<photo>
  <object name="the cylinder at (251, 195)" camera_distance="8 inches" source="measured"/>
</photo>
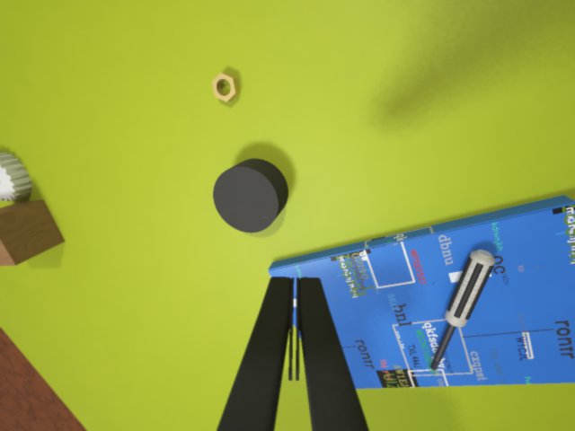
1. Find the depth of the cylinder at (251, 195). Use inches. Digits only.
8
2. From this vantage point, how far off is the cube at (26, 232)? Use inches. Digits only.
11
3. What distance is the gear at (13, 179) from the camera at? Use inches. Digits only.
11
